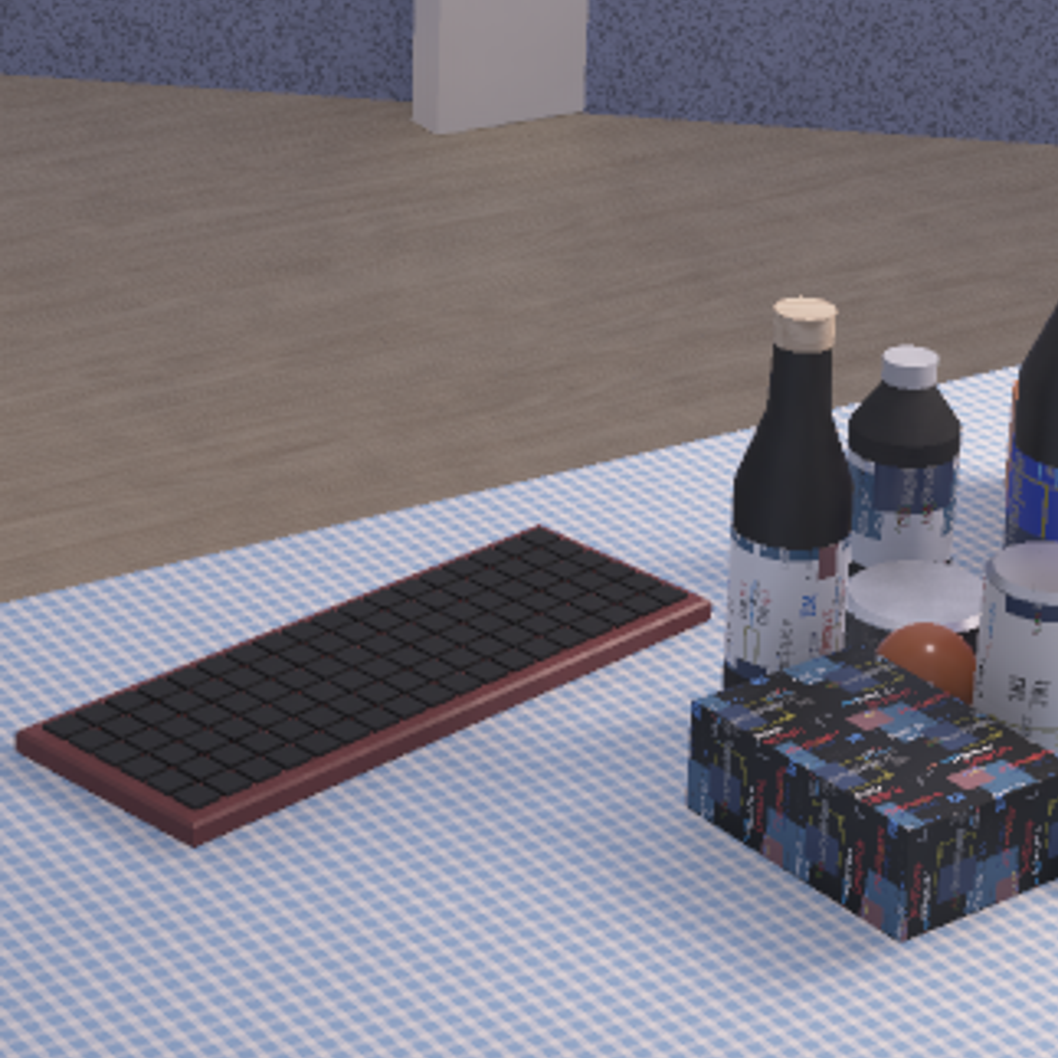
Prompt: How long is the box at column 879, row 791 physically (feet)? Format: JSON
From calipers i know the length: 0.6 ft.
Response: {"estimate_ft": 0.6}

